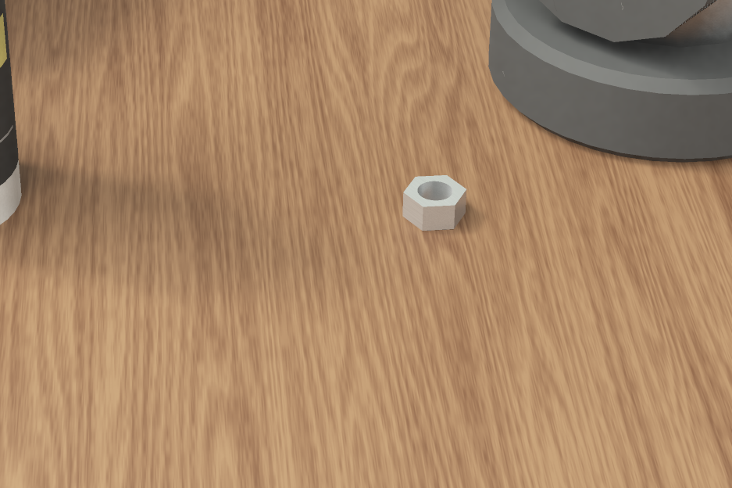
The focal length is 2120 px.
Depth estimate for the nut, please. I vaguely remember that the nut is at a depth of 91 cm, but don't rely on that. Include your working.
Real size ≈ 2.1 cm
Endpoints: (403, 202), (465, 202)
Apparent size = 465 − 403 = 62 px
Distance from the camera = focal length × real size / apparent size = 2120 × 2.1 / 62 = 71.8 cm
